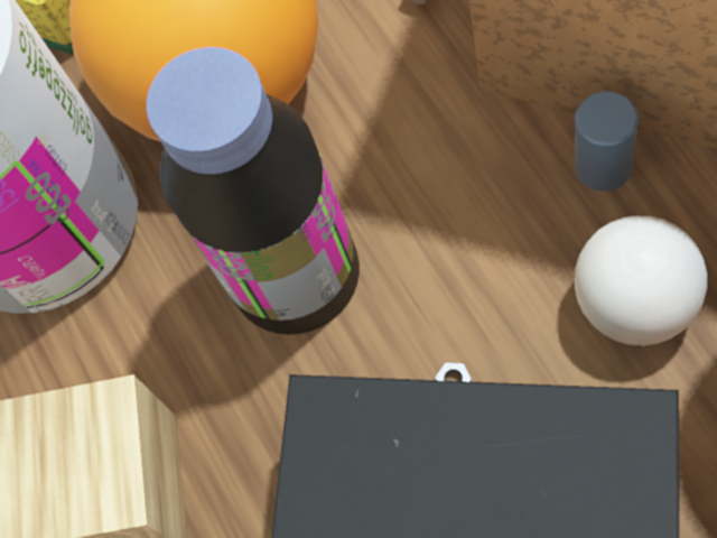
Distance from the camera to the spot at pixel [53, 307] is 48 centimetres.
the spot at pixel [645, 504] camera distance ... 37 centimetres.
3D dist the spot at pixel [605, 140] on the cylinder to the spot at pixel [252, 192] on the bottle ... 13 centimetres.
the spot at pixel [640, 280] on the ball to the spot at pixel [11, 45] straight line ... 21 centimetres.
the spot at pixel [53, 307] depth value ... 48 centimetres.
